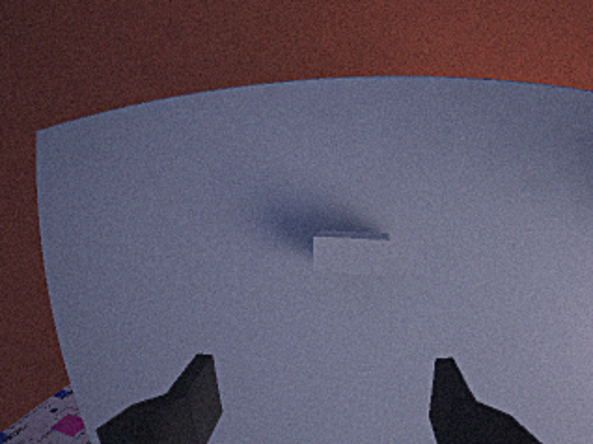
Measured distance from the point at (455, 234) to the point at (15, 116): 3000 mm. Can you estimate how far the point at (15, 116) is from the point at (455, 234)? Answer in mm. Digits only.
3000

